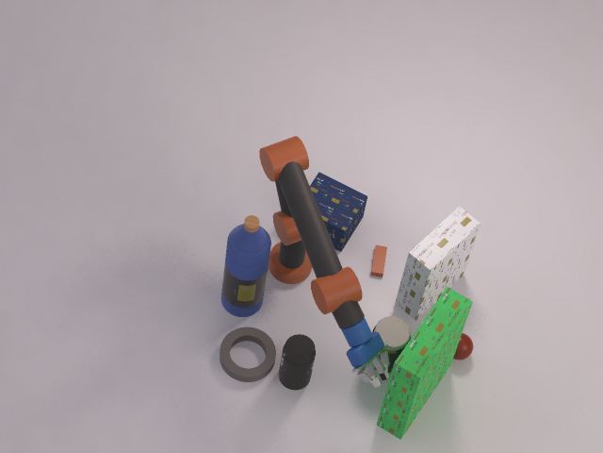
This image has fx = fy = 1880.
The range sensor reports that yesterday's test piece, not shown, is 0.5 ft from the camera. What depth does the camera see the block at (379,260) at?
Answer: 13.1 ft.
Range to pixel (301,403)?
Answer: 12.6 ft.
